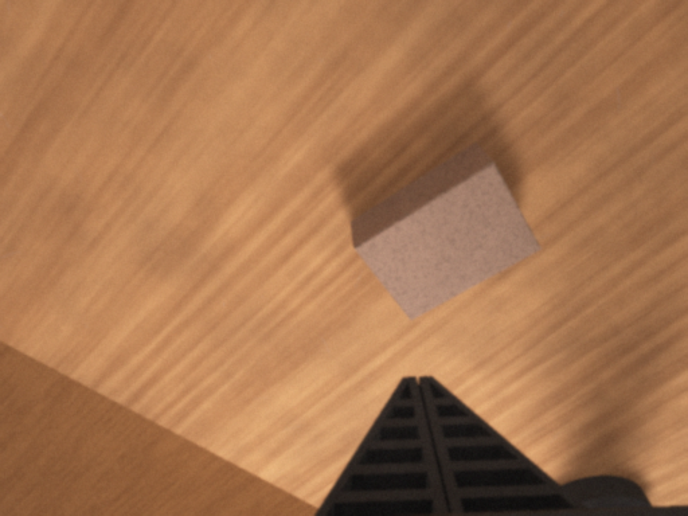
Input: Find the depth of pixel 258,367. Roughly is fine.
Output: 29 centimeters
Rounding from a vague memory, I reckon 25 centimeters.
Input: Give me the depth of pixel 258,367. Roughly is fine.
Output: 29 centimeters
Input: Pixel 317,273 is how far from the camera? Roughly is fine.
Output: 26 centimeters
